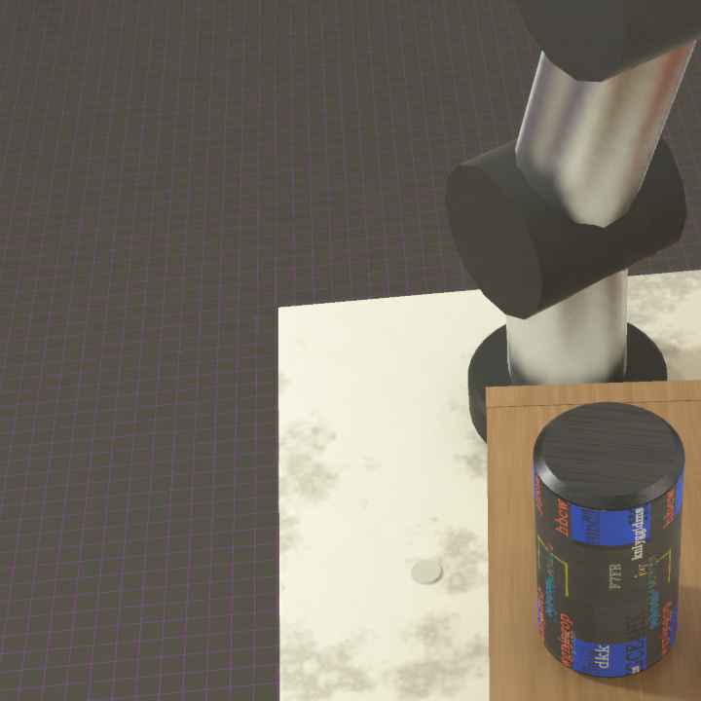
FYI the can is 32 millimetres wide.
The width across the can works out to 32 millimetres.
